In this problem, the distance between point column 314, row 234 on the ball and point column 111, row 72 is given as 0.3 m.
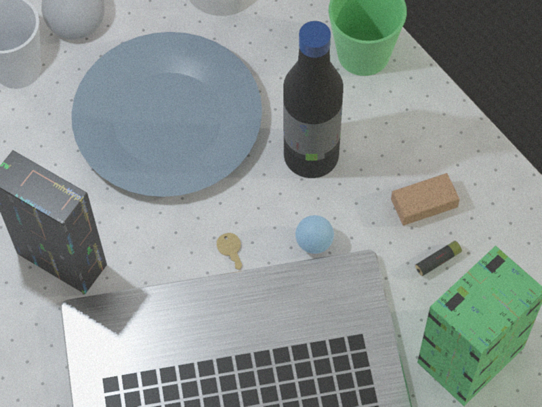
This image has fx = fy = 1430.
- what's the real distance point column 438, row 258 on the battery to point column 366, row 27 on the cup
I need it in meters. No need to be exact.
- 0.3 m
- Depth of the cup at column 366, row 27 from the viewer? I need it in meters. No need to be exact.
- 1.6 m
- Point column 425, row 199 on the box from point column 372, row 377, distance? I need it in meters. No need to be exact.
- 0.2 m
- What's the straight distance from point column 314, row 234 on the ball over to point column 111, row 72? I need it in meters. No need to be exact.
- 0.3 m
